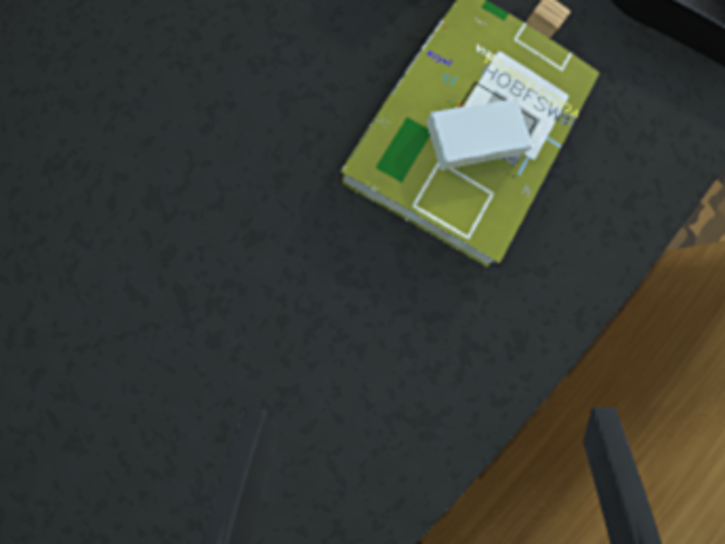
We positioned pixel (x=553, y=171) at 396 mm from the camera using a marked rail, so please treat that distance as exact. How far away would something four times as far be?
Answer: 1584 mm
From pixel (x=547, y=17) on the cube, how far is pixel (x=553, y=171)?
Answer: 131 mm
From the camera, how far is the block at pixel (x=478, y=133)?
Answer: 343 mm
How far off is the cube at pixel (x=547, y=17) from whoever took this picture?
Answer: 383 mm
